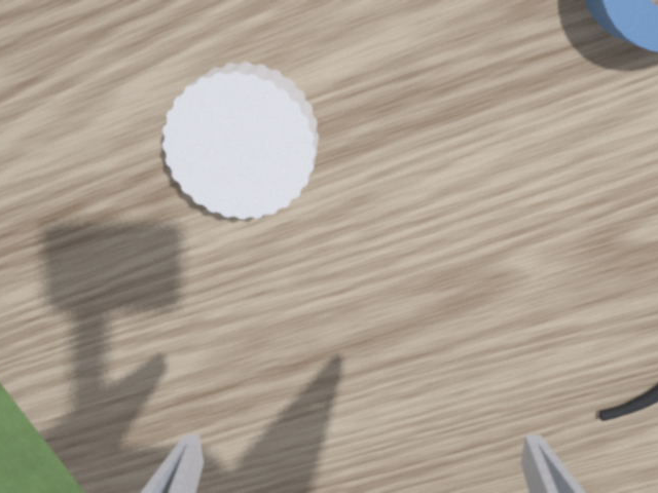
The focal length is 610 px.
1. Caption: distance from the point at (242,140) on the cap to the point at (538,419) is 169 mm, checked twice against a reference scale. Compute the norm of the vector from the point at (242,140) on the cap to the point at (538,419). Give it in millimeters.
169 mm
